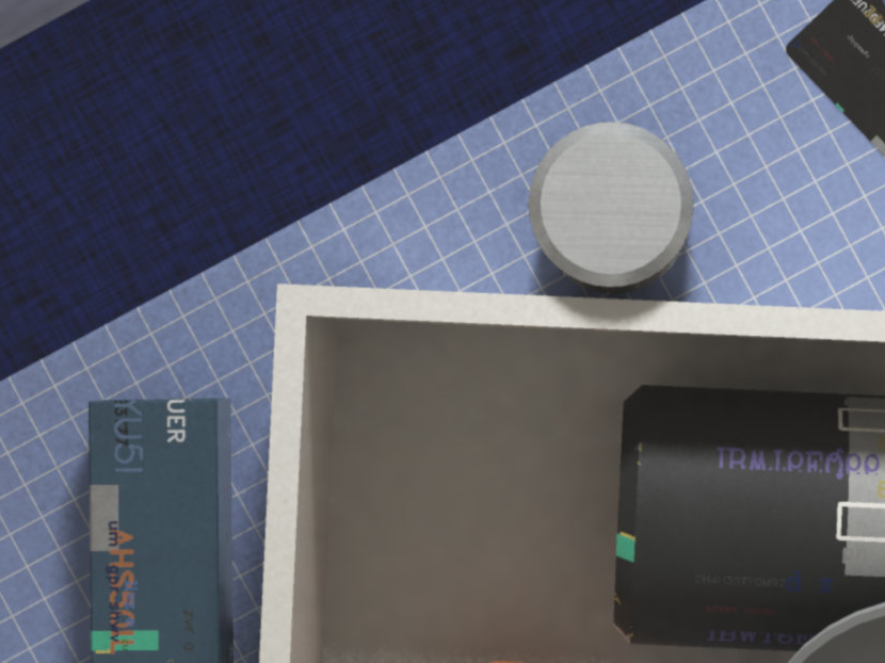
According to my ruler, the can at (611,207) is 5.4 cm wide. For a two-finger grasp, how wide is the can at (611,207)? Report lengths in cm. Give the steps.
Real size: about 5.4 cm (as stated)
There's nothing to calculate: the width is 5.4 cm.
